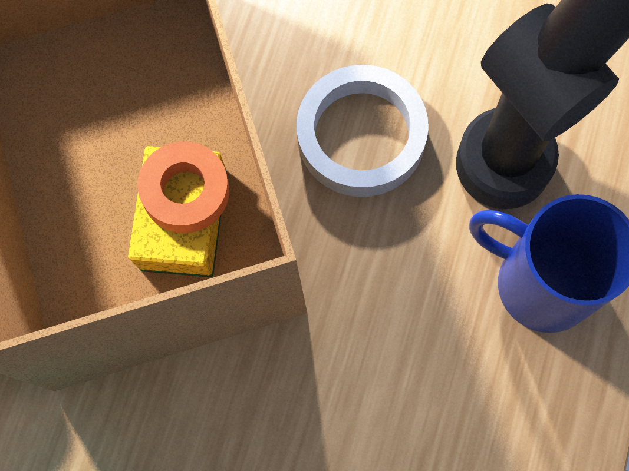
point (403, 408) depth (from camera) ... 67.3 centimetres
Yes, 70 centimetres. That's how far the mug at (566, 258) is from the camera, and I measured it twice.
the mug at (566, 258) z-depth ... 70 centimetres
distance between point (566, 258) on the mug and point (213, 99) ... 31.3 centimetres
